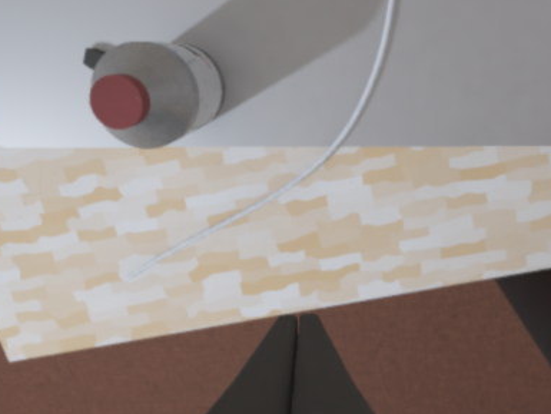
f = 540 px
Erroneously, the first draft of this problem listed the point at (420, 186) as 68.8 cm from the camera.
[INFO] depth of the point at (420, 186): 43.9 cm
